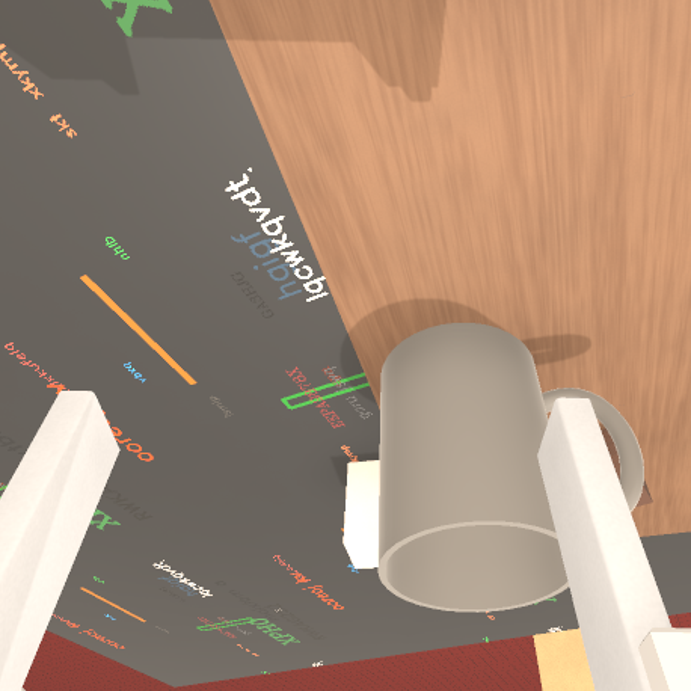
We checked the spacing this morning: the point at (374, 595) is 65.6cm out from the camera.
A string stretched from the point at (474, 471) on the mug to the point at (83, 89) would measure 25.9cm.
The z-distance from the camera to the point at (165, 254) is 33.8cm.
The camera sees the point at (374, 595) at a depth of 65.6cm.
